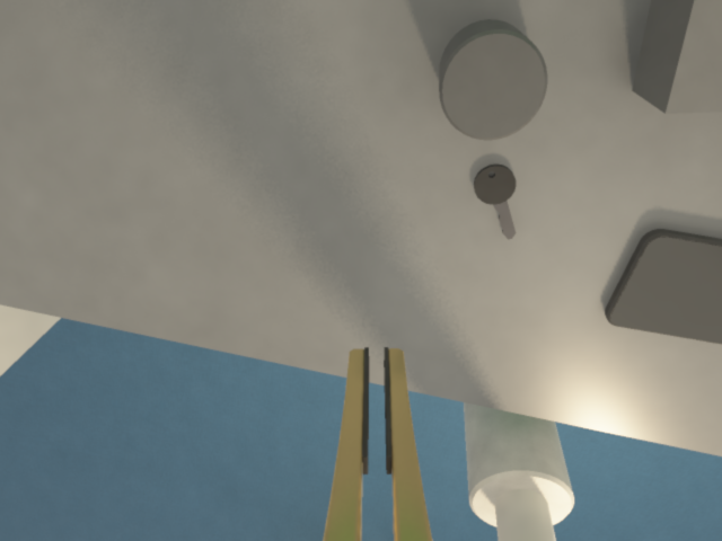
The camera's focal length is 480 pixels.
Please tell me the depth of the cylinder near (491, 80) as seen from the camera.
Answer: About 21.3cm
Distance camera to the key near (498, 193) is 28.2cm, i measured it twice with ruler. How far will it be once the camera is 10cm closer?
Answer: 18.2cm
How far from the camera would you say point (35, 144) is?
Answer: About 31cm
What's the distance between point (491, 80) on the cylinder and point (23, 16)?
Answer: About 25.3cm
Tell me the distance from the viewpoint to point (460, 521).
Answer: About 183.9cm
